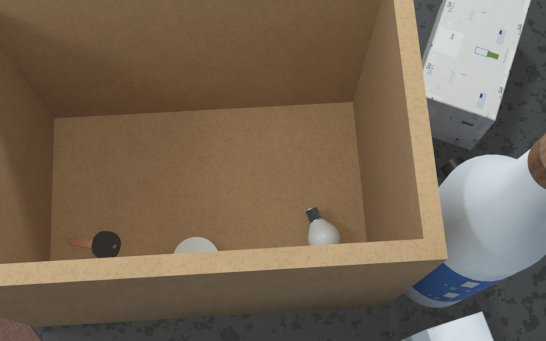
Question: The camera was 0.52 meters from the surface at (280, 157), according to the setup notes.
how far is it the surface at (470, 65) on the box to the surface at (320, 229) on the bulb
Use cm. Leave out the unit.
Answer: 14.6

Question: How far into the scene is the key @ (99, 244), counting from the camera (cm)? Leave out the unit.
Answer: 49.8

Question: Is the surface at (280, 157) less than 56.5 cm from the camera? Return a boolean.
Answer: true

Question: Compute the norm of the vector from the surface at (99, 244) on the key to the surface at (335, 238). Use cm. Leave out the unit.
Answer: 16

